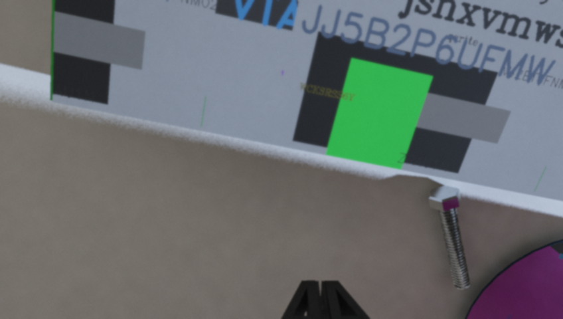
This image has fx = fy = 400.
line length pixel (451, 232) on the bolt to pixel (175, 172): 8.1 centimeters
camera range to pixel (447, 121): 9 centimeters
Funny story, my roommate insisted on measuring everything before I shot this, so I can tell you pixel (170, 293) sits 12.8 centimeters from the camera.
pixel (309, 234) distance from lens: 12.2 centimeters
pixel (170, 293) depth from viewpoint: 12.8 centimeters
